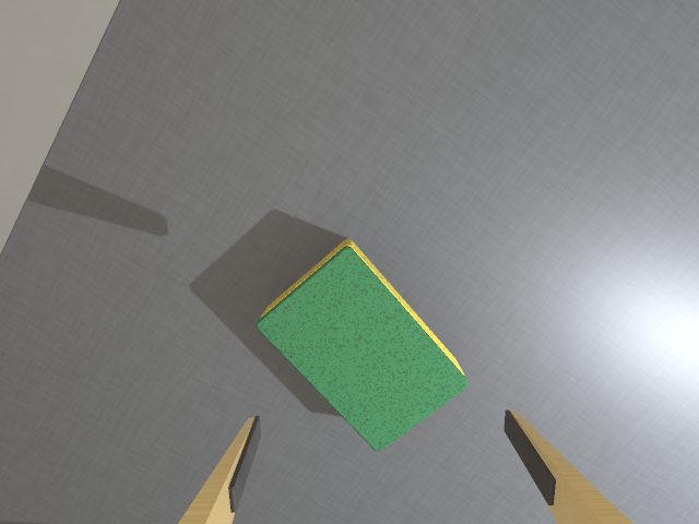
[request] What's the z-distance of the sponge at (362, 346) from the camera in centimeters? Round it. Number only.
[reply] 22
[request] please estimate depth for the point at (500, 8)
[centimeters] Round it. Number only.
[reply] 21
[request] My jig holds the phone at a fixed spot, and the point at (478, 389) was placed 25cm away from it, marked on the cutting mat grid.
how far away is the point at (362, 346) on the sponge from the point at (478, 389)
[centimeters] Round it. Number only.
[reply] 9
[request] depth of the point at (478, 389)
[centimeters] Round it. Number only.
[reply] 25
